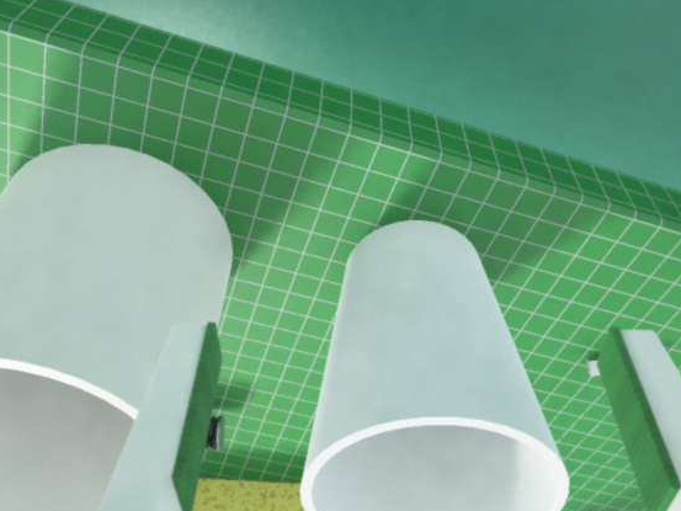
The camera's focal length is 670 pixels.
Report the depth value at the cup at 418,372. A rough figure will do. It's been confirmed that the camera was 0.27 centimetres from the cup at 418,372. That 0.27 centimetres doesn't fit this picture. I'd estimate 18 centimetres.
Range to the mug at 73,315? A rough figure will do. 17 centimetres
